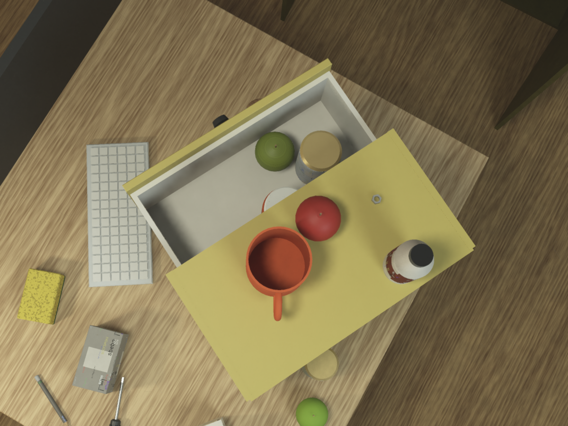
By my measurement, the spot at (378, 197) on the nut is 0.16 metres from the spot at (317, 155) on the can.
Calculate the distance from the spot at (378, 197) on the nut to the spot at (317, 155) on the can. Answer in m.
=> 0.16 metres.
